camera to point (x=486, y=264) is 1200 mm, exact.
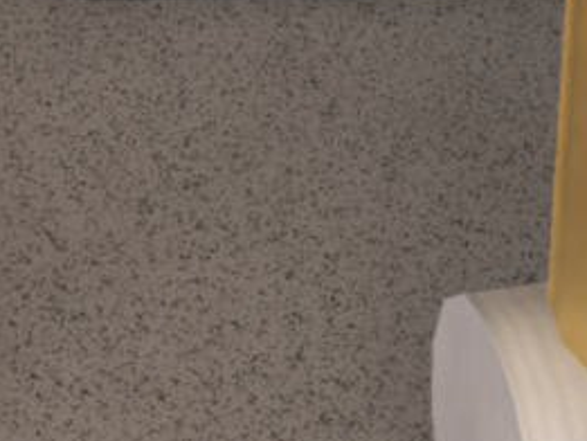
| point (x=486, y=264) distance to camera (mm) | 1200 |
